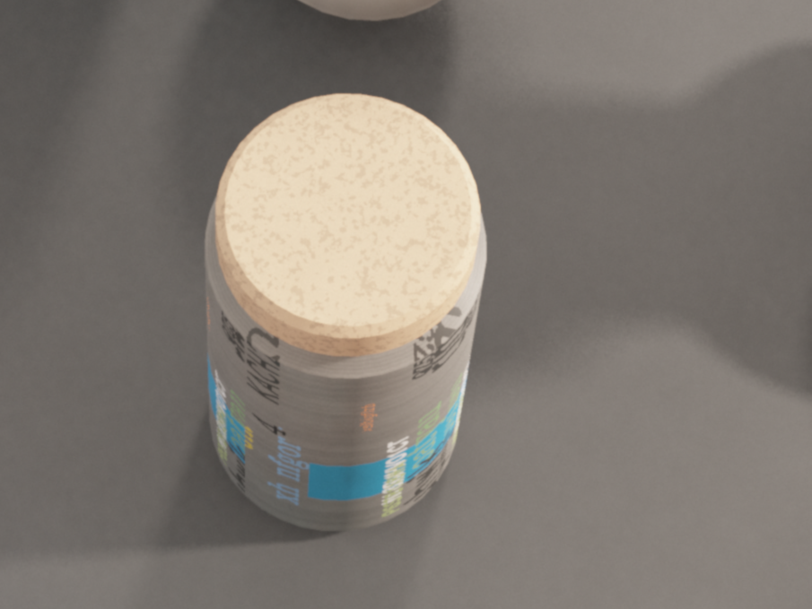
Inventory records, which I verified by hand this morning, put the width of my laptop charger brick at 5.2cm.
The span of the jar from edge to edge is 6cm.
